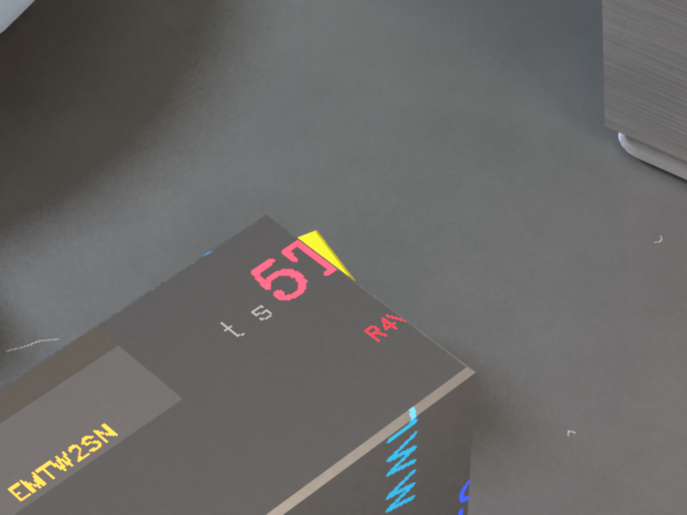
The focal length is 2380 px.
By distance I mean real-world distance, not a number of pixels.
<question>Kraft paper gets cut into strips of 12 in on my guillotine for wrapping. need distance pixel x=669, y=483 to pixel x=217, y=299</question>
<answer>roughly 9.1 in</answer>
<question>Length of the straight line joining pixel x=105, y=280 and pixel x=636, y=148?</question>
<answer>About 5 in apart.</answer>
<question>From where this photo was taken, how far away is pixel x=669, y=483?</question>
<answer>19.4 in from the camera.</answer>
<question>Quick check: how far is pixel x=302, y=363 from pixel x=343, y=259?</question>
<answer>Straight line: 10.5 in.</answer>
